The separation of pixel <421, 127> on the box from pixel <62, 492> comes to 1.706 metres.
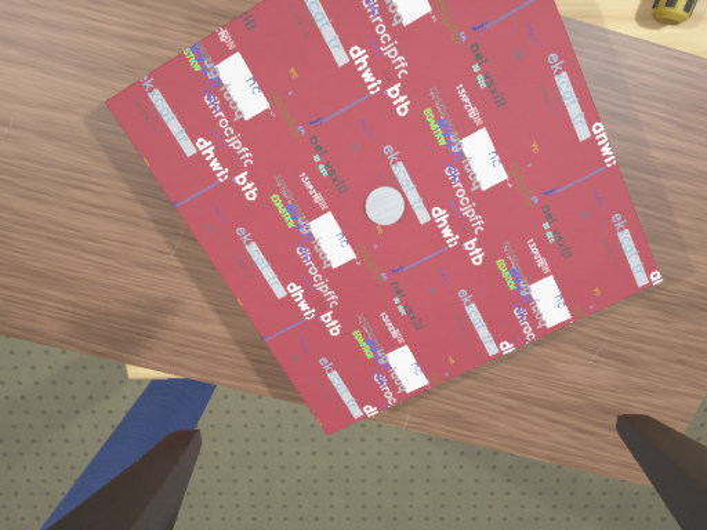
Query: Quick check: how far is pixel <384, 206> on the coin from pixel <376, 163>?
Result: 0.025 metres
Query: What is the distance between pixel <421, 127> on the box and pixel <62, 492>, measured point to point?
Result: 1.706 metres
